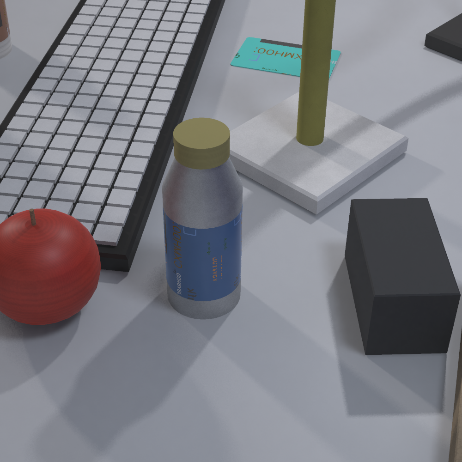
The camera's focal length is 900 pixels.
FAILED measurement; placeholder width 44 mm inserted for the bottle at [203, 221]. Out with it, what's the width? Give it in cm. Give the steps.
Depth ~ 49.8 cm
Edge pixels: (163, 218), (241, 218)
Span in the image = 241 - 163 = 78 px
Actual span = depth * span in the image / focal length = 49.8 * 78 / 900 = 4.3 cm
